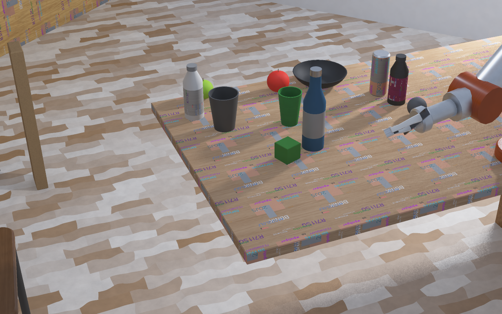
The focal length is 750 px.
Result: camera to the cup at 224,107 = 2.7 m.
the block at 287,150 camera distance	2.5 m
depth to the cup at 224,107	2.7 m
